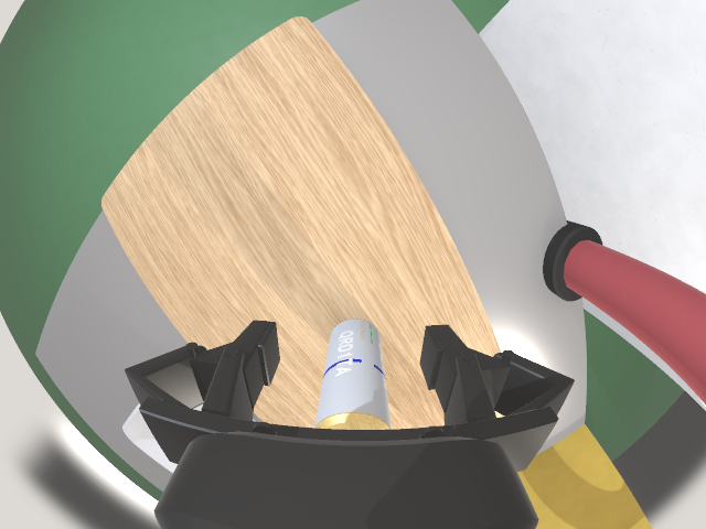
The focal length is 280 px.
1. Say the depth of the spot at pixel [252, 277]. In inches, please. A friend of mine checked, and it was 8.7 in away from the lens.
8.7 in.
